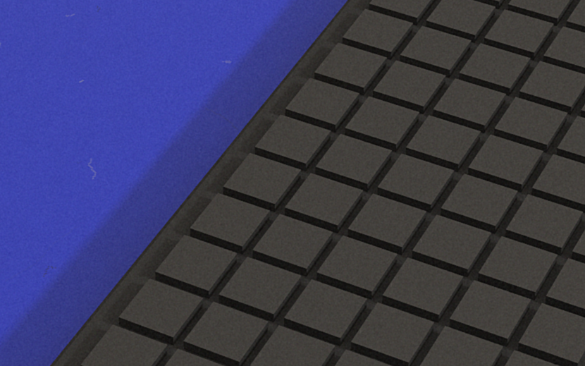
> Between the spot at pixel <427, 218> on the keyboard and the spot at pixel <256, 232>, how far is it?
Approximately 47 mm.
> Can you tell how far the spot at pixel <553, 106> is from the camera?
Approximately 603 mm.
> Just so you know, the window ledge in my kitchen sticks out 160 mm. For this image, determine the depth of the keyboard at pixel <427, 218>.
Approximately 568 mm.
